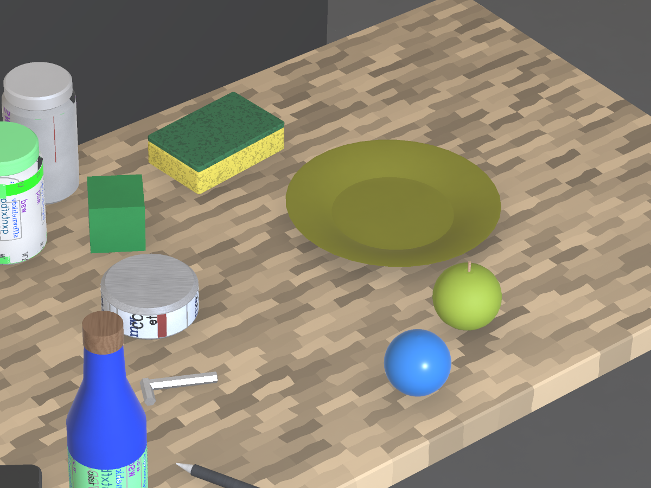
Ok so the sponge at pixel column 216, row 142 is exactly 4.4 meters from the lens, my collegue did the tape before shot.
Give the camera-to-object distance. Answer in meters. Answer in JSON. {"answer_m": 4.4}
